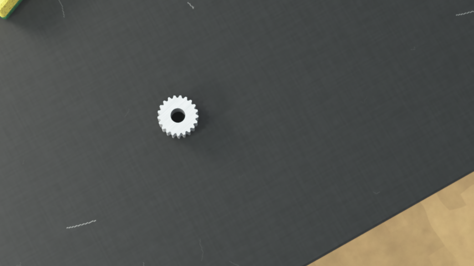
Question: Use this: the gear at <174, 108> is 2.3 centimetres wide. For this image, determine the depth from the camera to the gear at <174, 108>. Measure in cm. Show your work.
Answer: Real size ≈ 2.3 cm (your figure)
Edge pixels: (157, 117), (197, 117)
Size in the image = 197 - 157 = 40 px
Focal length ≈ 850 px
Depth = focal length * real size / size in the image = 850 * 2.3 / 40 = 48.9 cm
